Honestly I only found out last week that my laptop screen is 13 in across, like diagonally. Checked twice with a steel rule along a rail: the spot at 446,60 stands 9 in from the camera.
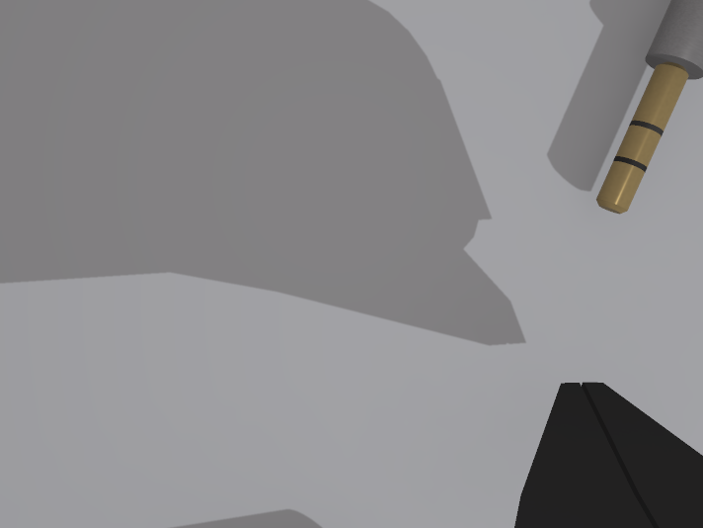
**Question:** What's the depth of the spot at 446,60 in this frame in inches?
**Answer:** According to the information above, 9 in.

